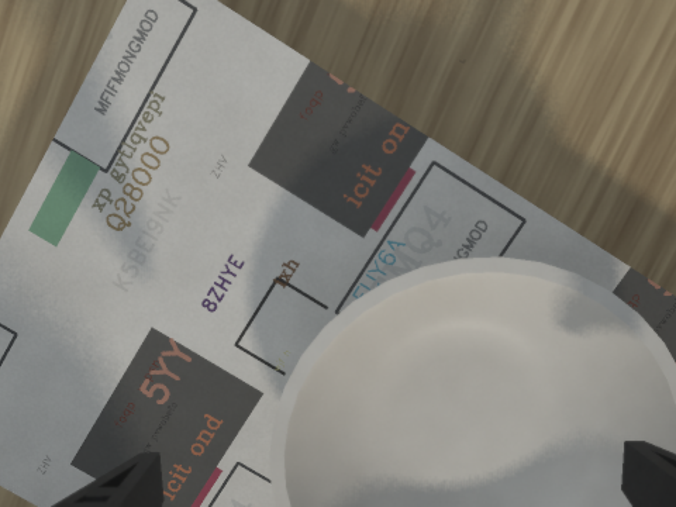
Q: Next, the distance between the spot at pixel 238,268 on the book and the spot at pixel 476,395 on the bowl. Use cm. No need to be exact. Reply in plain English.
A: Close to 6cm.
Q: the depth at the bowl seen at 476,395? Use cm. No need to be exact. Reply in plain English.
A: It's about 15cm away.
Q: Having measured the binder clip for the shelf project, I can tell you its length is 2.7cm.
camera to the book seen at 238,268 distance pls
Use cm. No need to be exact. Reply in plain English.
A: I'd estimate 14cm.
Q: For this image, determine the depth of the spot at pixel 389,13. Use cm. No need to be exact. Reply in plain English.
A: It's about 16cm away.
